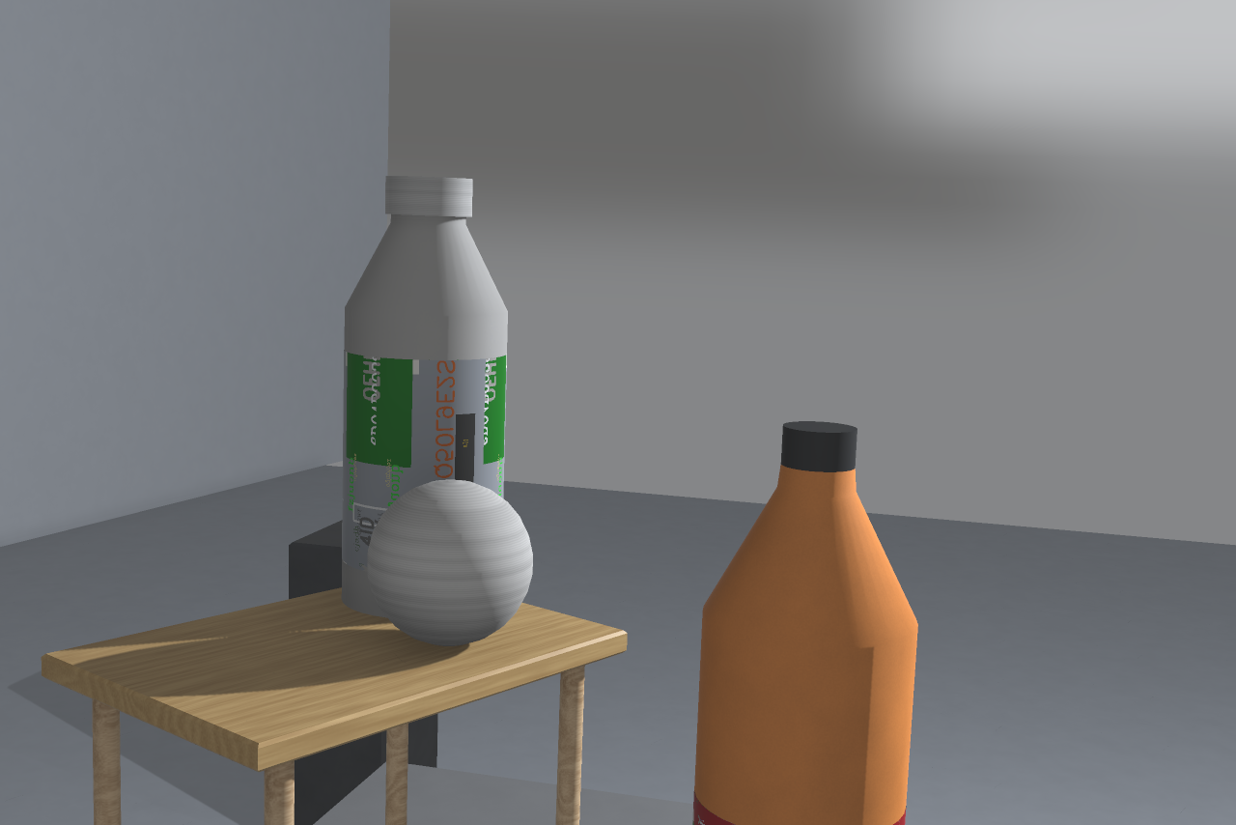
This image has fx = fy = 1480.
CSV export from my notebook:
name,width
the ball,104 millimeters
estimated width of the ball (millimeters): 104
